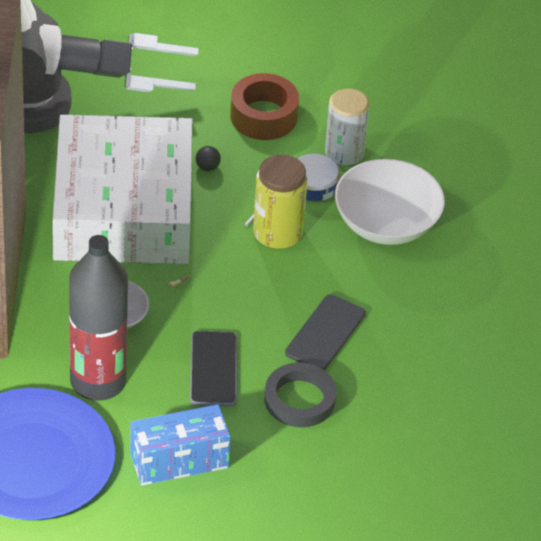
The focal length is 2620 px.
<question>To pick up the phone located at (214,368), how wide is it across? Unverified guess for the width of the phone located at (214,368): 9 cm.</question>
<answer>7 cm</answer>
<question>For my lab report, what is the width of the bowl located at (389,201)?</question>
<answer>18 cm</answer>
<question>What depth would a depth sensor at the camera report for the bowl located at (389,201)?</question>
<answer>434 cm</answer>
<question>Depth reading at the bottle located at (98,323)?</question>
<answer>391 cm</answer>
